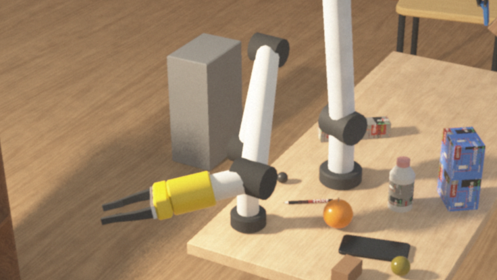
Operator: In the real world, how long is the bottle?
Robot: My estimate is 13 cm.
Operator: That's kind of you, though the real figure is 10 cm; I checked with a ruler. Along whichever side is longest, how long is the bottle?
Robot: The answer is 10 cm.
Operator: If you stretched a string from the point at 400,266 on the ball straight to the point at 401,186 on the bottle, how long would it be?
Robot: I get 20 cm.
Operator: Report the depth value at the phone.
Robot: The camera is 162 cm from the phone.
